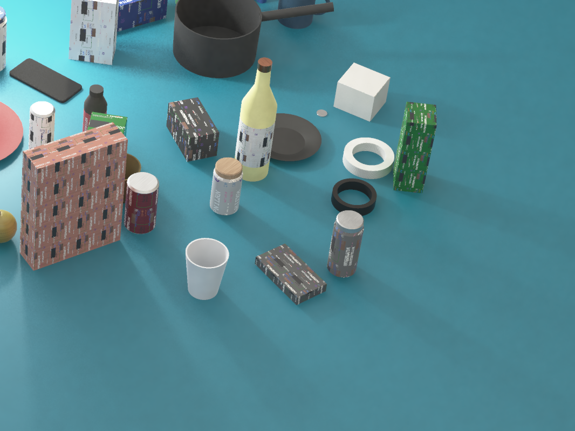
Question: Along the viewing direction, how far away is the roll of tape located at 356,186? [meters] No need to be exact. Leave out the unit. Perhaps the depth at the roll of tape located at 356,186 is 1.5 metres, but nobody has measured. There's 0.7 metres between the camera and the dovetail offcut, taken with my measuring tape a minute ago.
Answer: 4.4

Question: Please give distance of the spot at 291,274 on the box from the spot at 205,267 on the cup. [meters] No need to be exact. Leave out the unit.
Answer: 0.2

